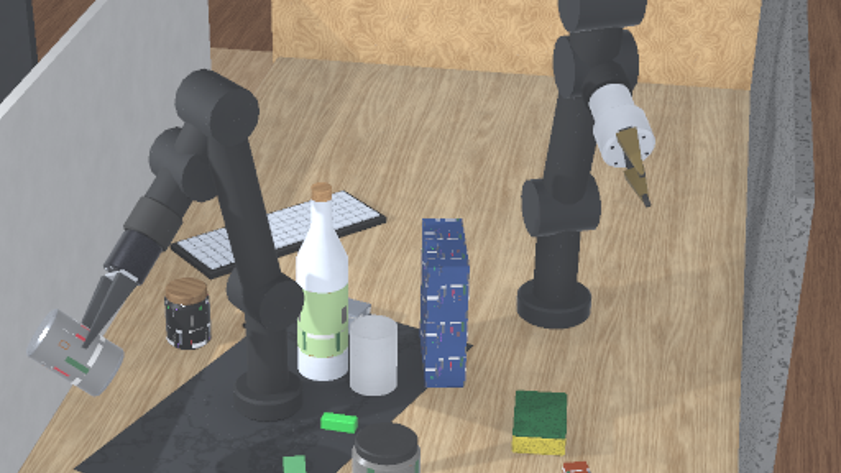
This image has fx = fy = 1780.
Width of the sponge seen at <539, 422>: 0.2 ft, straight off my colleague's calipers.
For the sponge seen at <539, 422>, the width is 0.2 ft.
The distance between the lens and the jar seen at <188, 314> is 7.6 ft.
